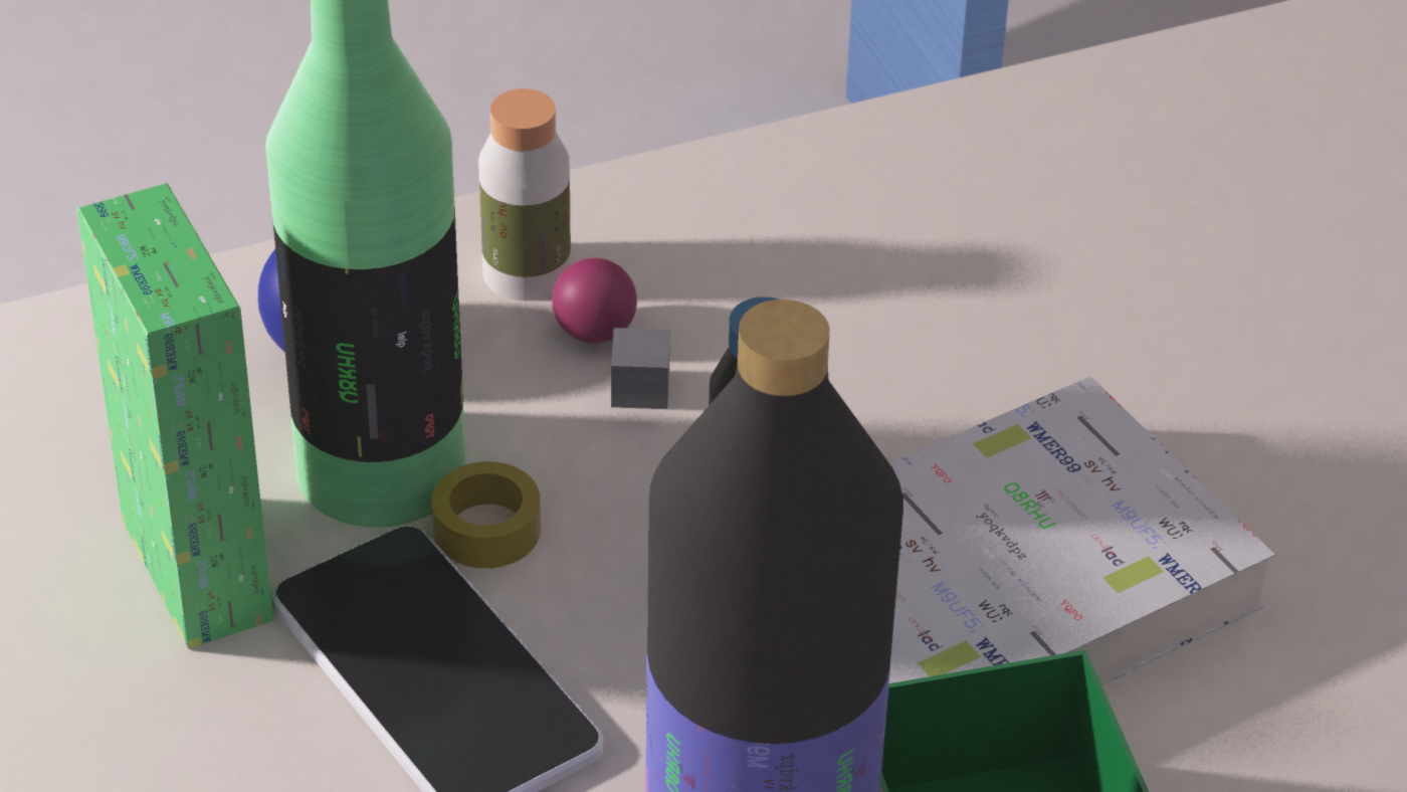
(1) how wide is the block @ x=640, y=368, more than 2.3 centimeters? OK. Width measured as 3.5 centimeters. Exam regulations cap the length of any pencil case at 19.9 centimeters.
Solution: yes
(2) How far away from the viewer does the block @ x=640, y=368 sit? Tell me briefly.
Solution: 199 centimeters from the camera.
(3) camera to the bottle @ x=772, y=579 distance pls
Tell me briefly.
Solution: 146.8 centimeters.
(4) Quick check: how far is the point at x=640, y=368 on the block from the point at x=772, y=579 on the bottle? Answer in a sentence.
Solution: It comes to 53.6 centimeters.
